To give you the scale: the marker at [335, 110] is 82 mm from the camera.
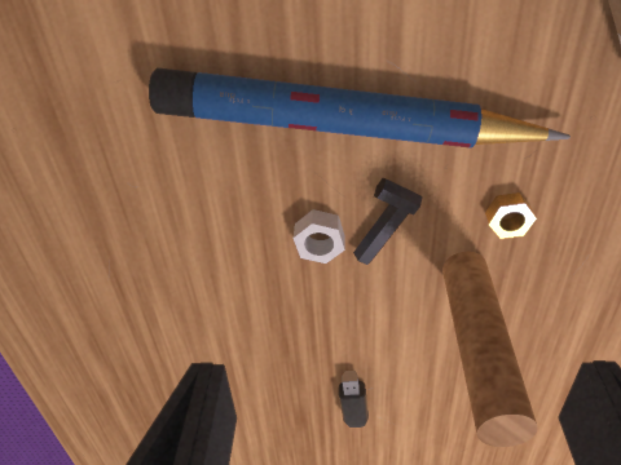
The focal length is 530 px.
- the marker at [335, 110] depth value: 82 mm.
